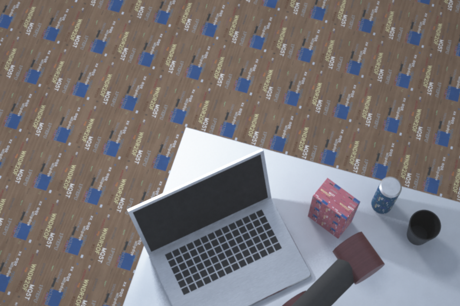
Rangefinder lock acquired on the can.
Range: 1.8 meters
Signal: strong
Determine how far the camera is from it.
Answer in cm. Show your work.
Distance ≈ 180.0 cm, as given
There's nothing to calculate: the depth is 180.0 cm.
